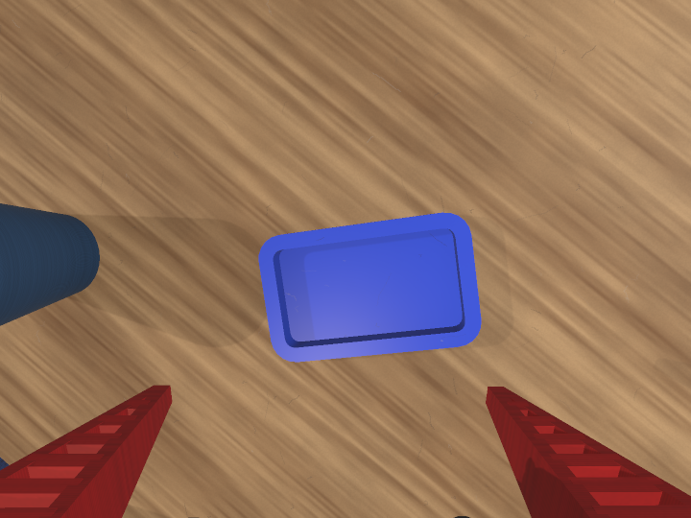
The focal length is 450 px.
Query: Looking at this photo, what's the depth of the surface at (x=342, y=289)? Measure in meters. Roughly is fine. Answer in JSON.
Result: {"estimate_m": 0.23}
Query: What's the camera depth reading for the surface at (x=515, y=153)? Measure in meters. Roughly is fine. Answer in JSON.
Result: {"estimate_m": 0.22}
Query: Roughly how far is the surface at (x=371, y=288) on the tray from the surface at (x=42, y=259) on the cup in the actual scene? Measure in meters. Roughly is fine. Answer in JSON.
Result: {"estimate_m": 0.16}
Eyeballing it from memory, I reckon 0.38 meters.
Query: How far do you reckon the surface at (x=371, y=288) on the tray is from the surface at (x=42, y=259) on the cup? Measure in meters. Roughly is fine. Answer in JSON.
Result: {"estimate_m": 0.16}
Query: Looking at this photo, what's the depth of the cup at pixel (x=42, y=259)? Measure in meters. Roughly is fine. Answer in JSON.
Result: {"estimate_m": 0.21}
